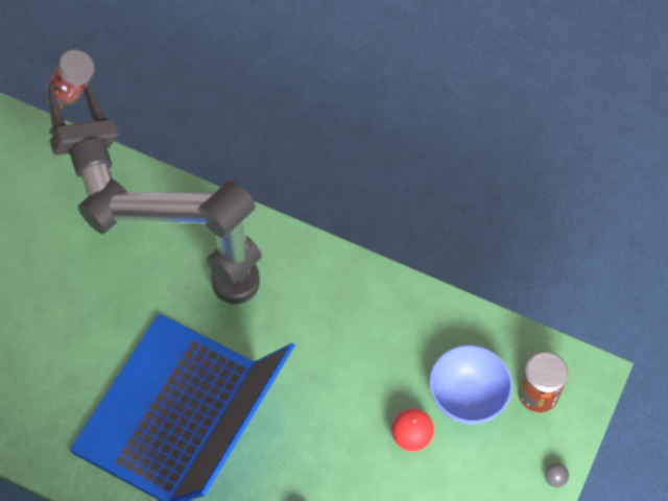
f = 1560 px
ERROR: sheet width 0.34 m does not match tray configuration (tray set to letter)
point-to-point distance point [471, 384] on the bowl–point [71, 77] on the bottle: 0.89 m
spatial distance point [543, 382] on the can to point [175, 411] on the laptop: 0.64 m
